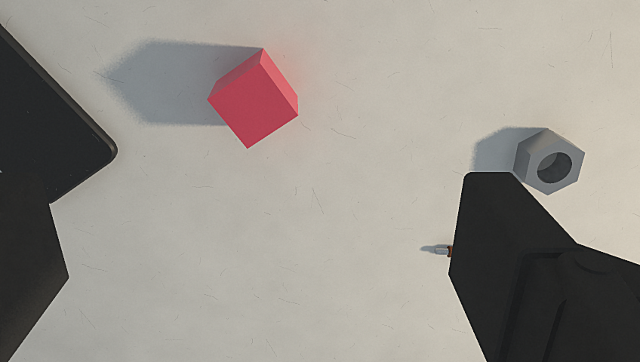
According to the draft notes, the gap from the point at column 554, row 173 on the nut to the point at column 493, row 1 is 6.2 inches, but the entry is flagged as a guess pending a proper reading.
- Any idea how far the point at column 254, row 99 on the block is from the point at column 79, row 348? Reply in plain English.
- Somewhere around 11.6 inches.
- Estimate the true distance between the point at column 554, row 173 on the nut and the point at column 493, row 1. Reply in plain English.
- Around 5.2 inches, point to point.
